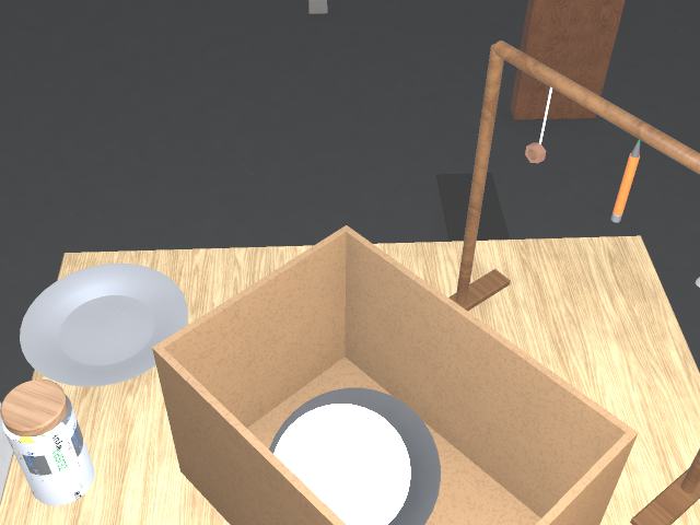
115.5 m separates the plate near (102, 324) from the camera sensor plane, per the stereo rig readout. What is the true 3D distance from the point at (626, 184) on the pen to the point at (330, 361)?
Around 43.5 centimeters
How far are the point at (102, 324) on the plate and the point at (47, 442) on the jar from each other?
Around 28.9 centimeters
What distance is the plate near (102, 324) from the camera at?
Roughly 115.5 centimeters. The 115.5 m figure must have the wrong number or unit.
